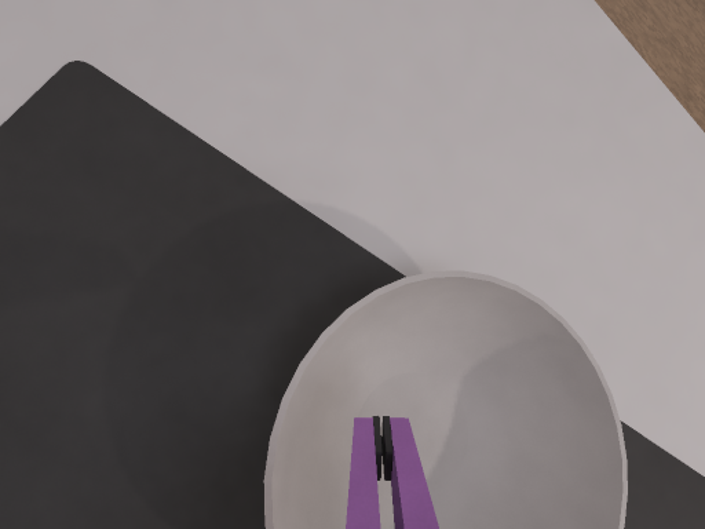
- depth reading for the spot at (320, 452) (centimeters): 21
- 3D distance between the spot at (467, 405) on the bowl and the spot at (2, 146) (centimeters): 30
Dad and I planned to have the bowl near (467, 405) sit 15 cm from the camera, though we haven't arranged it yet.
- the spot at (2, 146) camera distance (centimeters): 21
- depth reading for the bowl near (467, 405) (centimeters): 25
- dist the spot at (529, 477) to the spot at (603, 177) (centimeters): 23
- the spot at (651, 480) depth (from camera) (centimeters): 28
